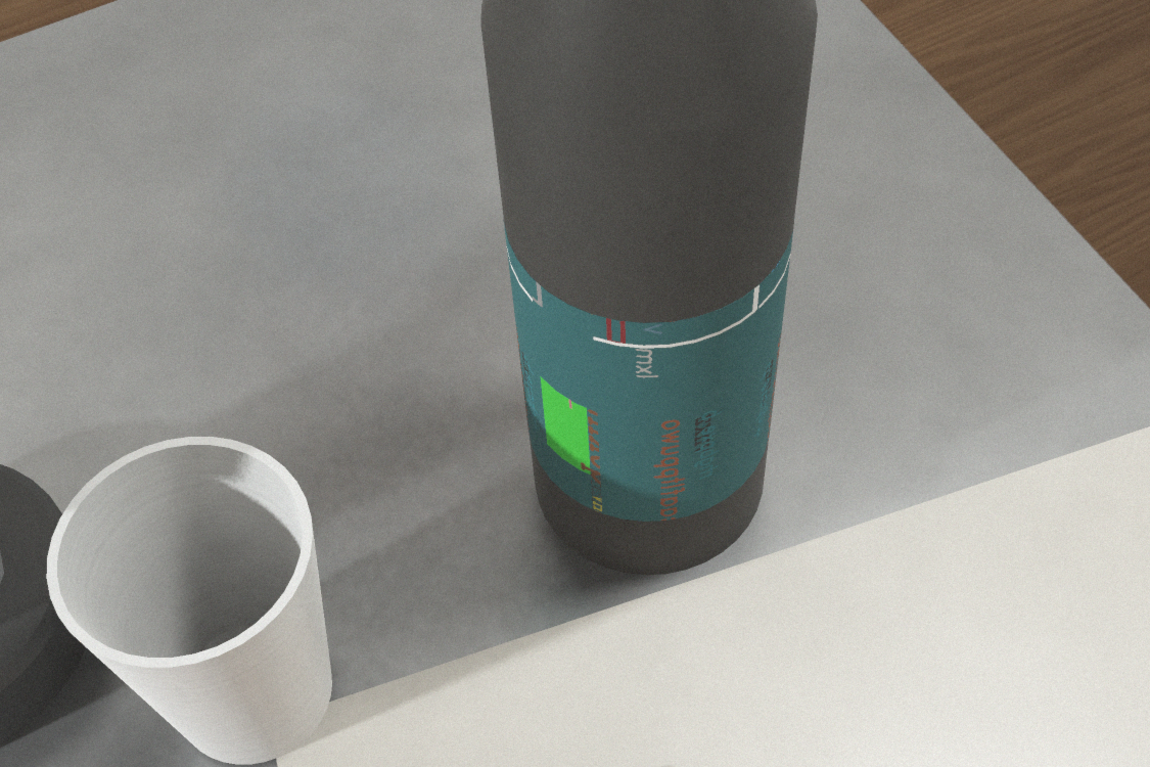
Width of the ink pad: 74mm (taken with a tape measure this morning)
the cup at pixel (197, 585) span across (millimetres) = 74
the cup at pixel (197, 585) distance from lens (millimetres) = 539
